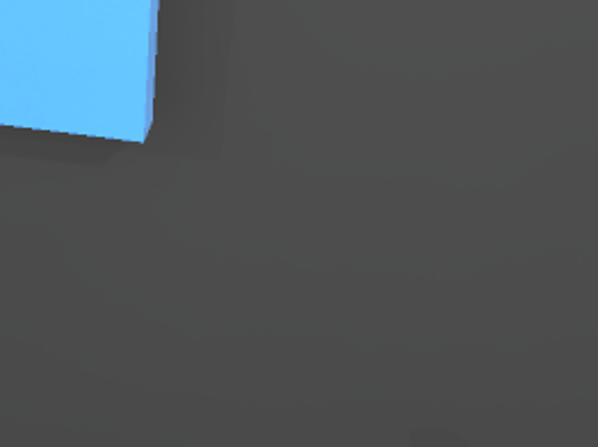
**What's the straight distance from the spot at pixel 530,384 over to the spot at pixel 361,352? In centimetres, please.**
3.2

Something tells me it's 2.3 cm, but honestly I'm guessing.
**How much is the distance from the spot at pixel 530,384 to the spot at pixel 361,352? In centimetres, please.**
3.2

